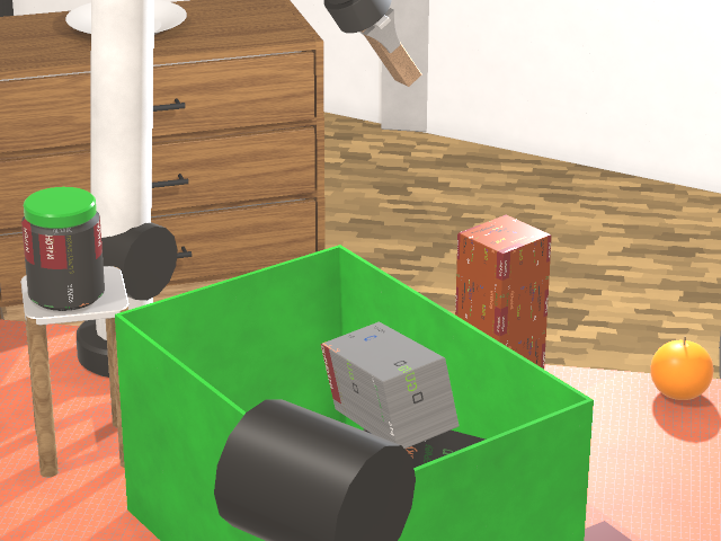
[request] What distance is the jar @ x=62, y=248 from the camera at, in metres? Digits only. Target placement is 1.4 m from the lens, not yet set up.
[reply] 1.76
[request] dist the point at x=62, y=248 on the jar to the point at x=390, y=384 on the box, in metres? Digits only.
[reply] 0.39
